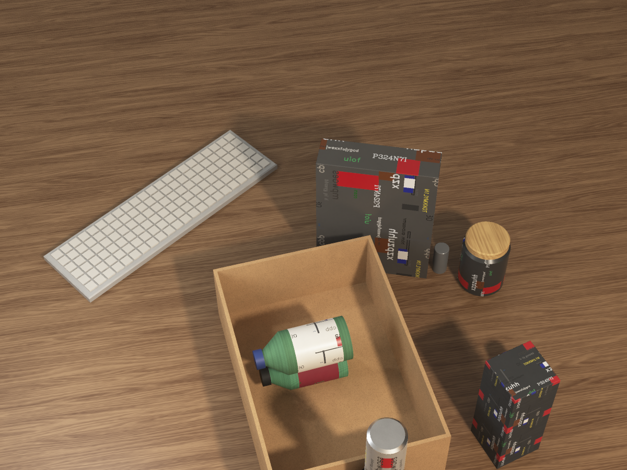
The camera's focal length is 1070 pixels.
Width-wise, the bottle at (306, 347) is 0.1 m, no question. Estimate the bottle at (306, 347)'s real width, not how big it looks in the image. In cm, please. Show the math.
Real span: about 10.0 cm (given)
There's nothing to calculate: the width is 10.0 cm.
